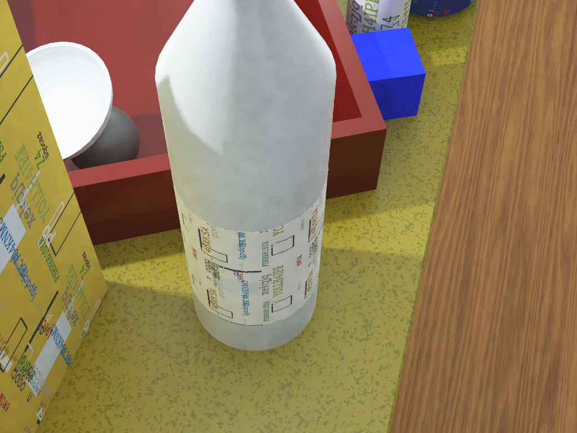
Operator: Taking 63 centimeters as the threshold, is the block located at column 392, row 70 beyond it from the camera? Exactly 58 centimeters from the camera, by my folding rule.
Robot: Nope
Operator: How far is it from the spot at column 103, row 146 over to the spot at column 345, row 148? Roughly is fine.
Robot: 16 centimeters
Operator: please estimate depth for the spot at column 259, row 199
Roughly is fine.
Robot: The camera is 38 centimeters from the spot at column 259, row 199.
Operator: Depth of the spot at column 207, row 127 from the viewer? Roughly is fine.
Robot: The camera is 34 centimeters from the spot at column 207, row 127.
